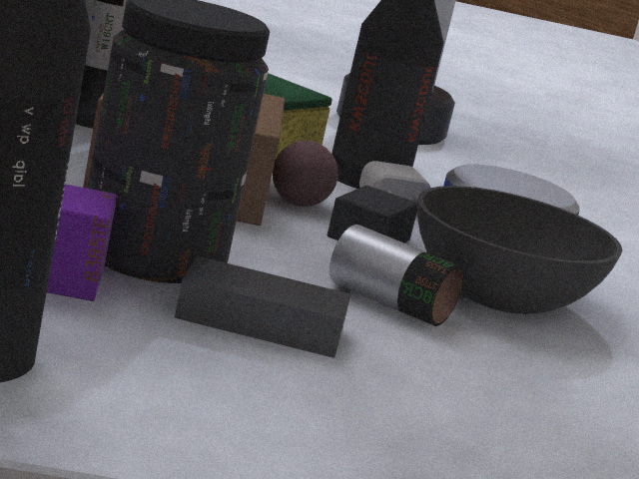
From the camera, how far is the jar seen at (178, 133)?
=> Around 65.1 cm.
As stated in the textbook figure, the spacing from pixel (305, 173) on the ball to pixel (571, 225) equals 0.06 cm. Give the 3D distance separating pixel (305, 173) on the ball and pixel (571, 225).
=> Roughly 15.8 cm. The 0.06 cm figure must have the wrong number or unit.
